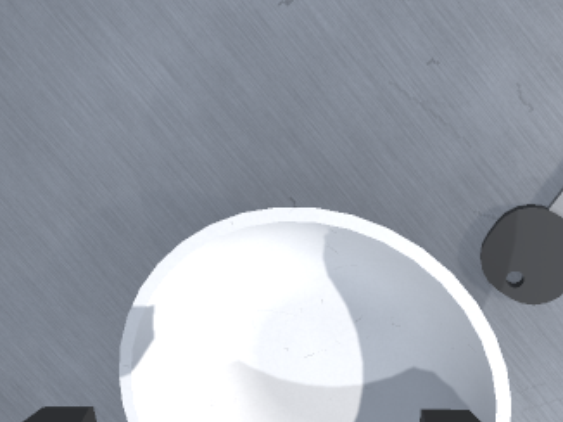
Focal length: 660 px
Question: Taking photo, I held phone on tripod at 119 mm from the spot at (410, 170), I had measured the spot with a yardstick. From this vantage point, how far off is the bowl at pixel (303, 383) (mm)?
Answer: The camera is 130 mm from the bowl at pixel (303, 383).

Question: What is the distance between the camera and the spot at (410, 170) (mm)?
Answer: It's 119 mm away.

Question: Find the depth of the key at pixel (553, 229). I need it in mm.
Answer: The camera is 111 mm from the key at pixel (553, 229).

